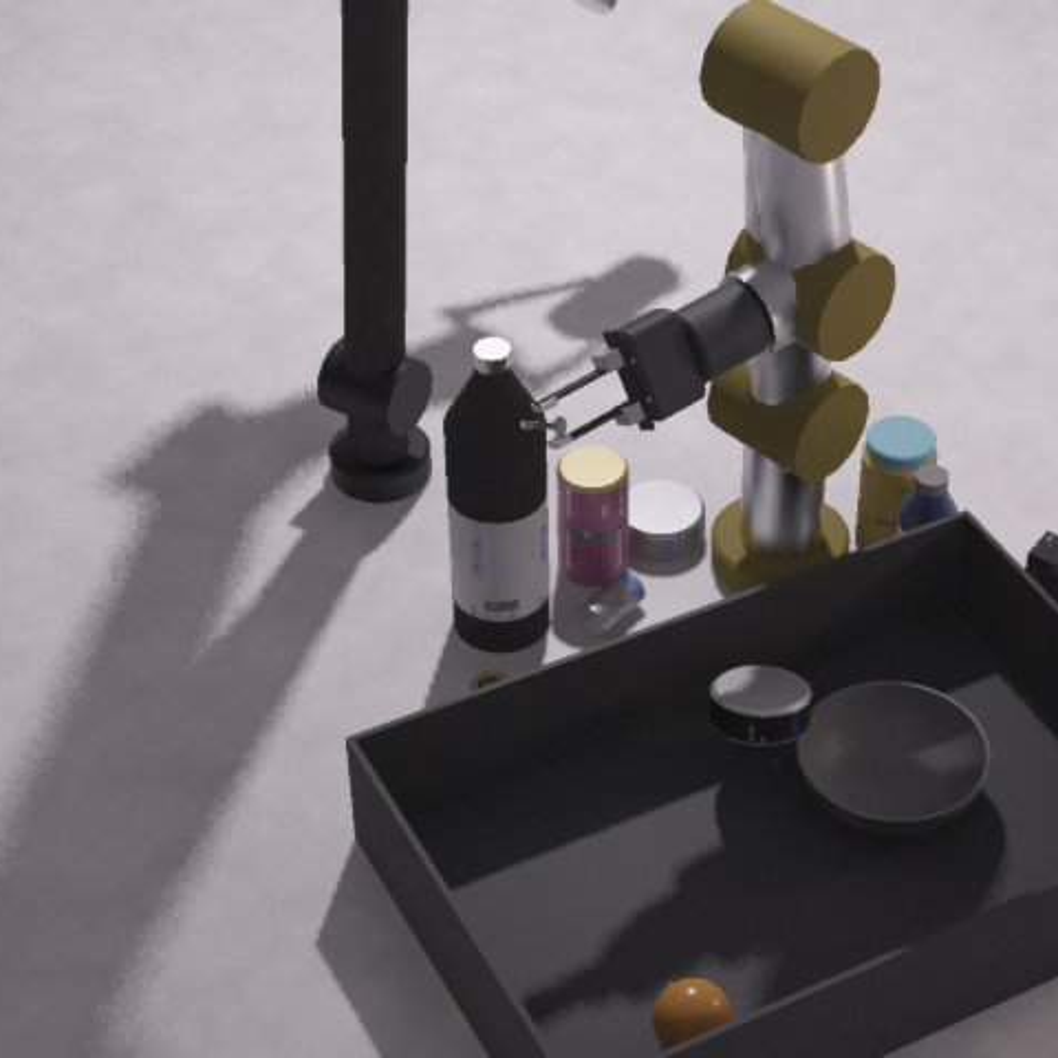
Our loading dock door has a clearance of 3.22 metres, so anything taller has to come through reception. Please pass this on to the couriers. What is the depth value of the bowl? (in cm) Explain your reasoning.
Actual size: about 16.0 cm
Endpoints: (799, 758), (988, 758)
Size in the image = 988 - 799 = 189 px
Focal length: about 2660 px
Depth = focal length * actual size / size in the image = 2660 * 16.0 / 189 = 225.2 cm
